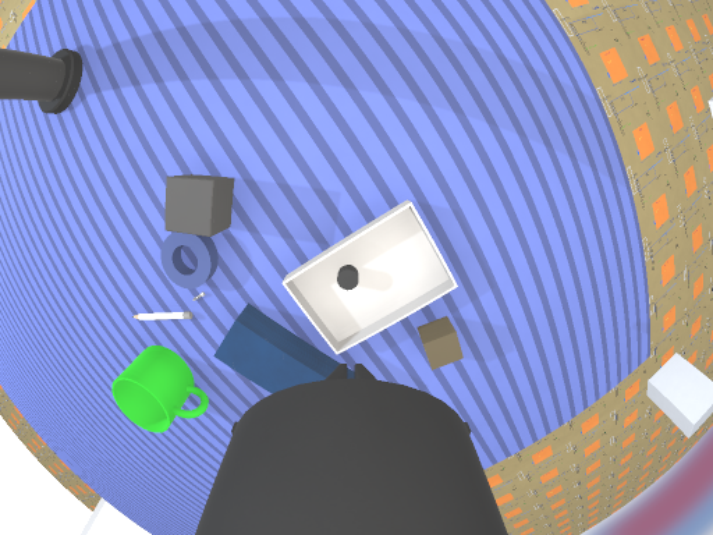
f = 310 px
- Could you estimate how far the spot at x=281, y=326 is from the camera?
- 0.326 m
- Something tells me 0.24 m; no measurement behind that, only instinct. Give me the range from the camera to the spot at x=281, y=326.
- 0.326 m
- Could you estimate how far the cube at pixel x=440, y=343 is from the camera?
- 0.295 m
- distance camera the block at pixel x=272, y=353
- 0.292 m
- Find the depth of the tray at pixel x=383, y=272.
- 0.306 m
